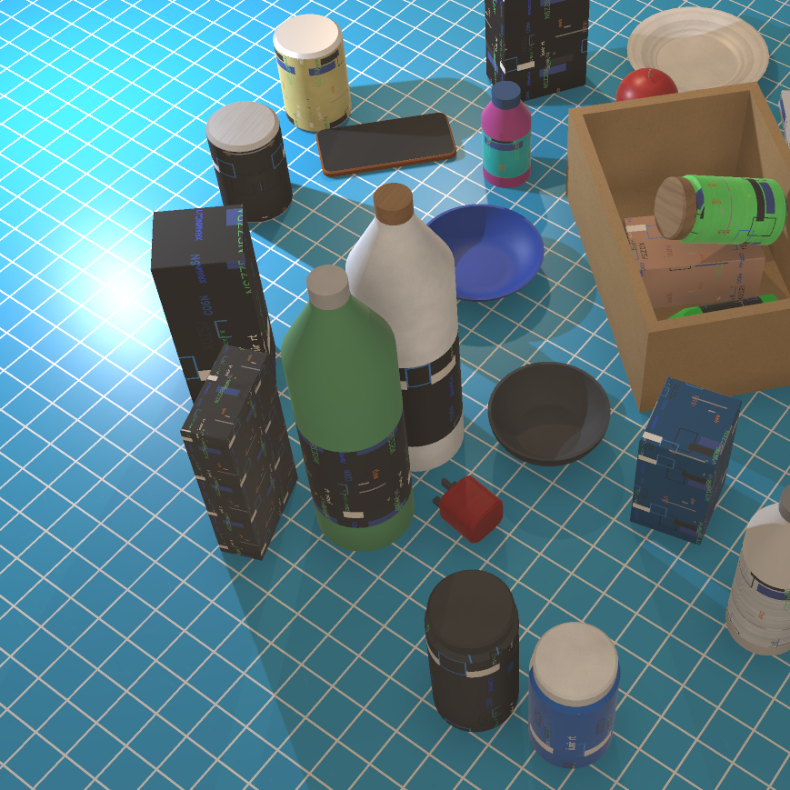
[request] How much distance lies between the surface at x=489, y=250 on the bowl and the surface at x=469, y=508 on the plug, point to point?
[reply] 13.4 inches
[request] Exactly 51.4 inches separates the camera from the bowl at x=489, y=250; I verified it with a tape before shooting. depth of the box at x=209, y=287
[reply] 42.3 inches
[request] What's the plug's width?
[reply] 1.6 inches
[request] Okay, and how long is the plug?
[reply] 2.2 inches
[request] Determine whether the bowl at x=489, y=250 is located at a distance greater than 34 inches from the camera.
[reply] yep
